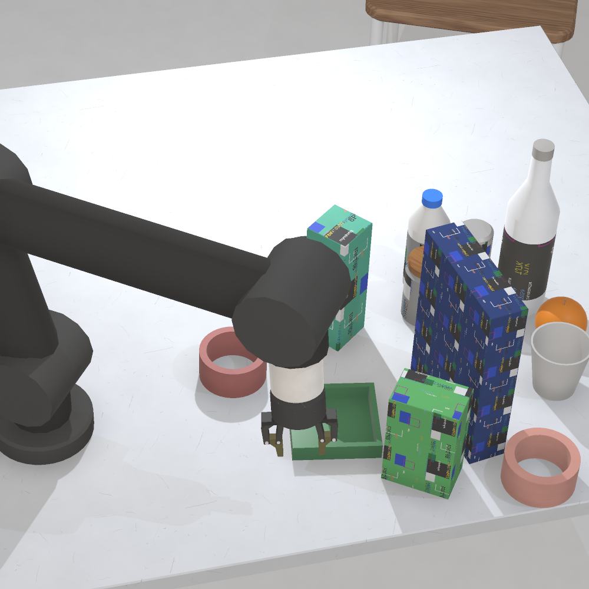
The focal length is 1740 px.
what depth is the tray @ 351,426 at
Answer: 8 feet
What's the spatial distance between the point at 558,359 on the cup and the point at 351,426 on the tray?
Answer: 1.1 feet
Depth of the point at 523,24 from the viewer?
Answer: 11.8 feet
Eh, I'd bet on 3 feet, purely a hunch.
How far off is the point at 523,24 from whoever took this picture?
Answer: 11.8 feet
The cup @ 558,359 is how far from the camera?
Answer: 8.2 feet
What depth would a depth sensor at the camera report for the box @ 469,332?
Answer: 7.5 feet
